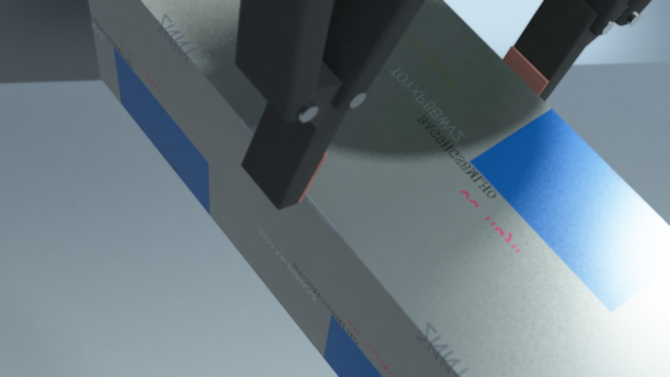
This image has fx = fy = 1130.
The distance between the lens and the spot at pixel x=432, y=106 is 29.6 centimetres.
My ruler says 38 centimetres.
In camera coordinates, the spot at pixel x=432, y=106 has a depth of 38 centimetres.
